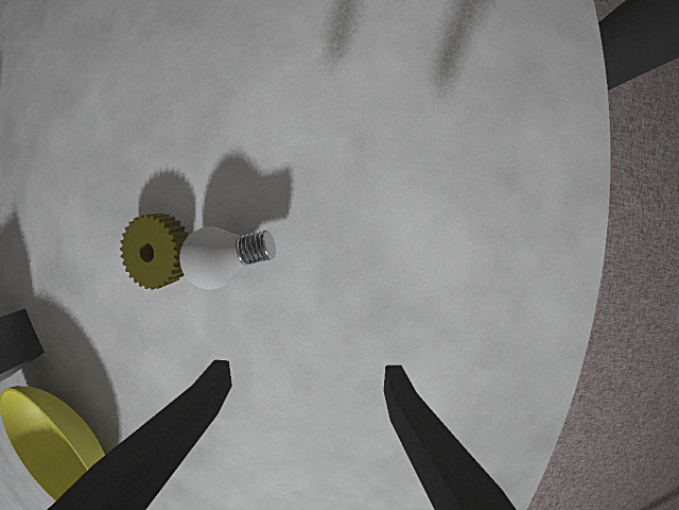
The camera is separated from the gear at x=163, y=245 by 7.7 inches.
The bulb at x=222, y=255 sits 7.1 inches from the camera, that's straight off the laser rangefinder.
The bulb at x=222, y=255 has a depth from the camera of 7.1 inches.
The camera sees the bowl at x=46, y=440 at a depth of 10.3 inches.
